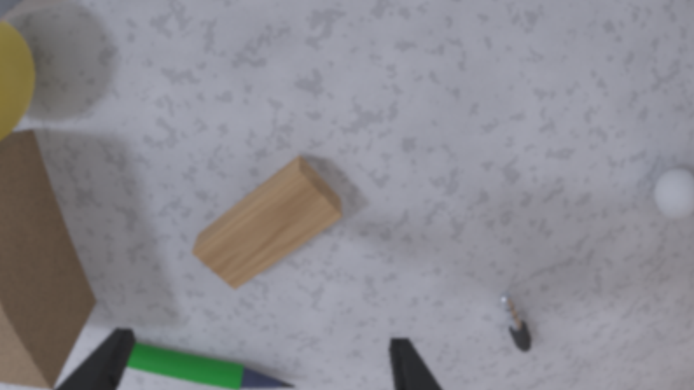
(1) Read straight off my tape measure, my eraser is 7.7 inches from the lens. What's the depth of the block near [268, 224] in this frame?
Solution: 7.8 inches
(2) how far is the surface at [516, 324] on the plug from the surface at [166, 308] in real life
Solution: 7.7 inches
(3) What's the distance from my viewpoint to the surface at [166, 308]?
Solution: 9.5 inches
